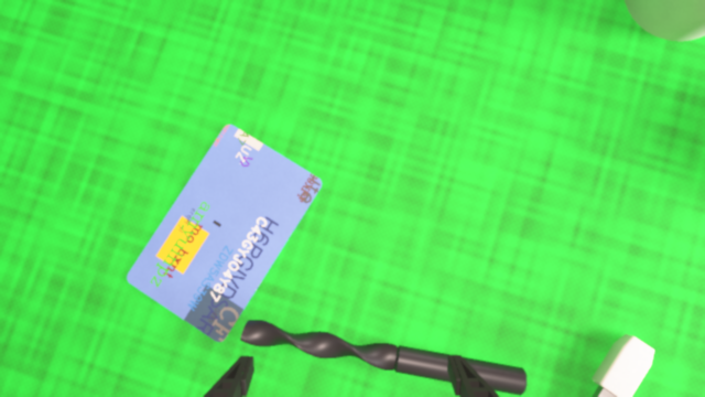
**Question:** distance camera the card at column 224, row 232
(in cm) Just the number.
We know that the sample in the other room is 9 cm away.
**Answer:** 23

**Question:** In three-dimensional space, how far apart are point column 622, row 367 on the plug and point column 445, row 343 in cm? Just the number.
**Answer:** 7

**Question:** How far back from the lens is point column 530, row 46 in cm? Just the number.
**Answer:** 23

